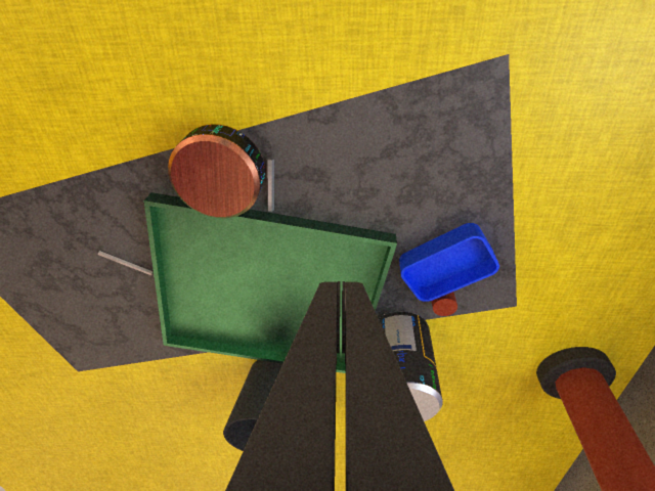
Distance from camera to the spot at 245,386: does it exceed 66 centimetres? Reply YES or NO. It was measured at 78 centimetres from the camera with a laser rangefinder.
YES
